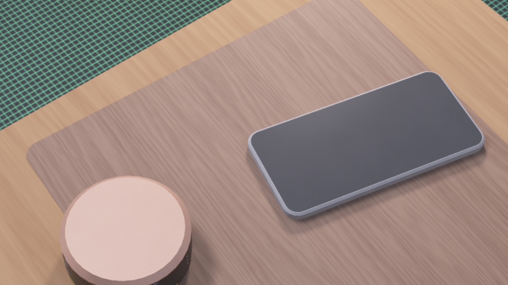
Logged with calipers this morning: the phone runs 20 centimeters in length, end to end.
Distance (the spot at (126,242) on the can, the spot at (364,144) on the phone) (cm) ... 24
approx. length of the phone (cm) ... 20
